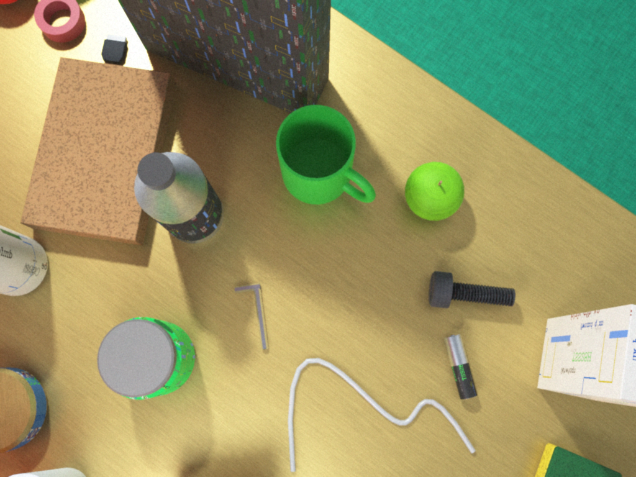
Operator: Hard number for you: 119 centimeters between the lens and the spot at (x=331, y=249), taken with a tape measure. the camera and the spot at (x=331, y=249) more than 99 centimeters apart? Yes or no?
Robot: Yes.
